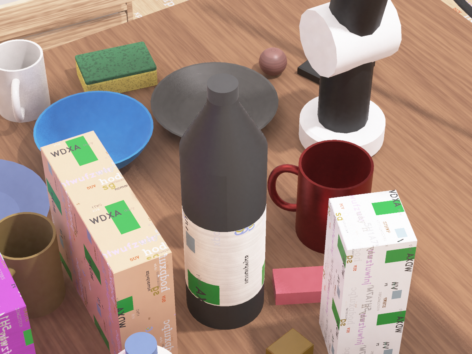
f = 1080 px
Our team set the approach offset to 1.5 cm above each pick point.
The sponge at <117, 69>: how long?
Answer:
Approx. 10.6 cm.
